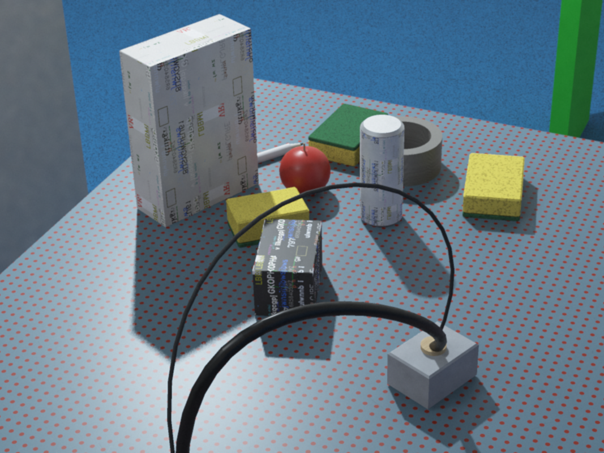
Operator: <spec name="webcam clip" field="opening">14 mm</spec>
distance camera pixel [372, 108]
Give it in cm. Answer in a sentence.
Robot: I'd estimate 183.2 cm.
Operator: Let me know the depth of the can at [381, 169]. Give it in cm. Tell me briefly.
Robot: About 151.7 cm from the camera.
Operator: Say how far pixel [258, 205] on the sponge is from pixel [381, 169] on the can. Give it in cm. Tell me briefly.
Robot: Estimated: 15.8 cm.
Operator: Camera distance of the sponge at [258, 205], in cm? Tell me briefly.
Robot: Roughly 154.7 cm.
